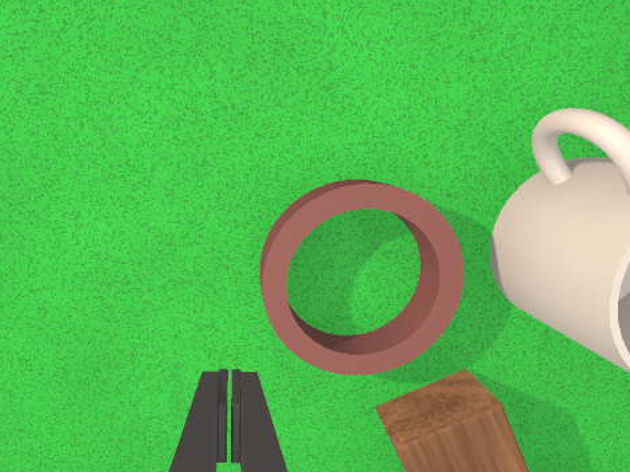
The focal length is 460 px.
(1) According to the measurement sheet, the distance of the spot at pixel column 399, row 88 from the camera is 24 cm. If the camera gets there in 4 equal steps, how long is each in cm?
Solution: That would be 6 cm.
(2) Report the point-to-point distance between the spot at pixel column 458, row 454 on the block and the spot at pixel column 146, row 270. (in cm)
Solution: 19 cm
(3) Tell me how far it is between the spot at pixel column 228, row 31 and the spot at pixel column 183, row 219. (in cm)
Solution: I get 9 cm.
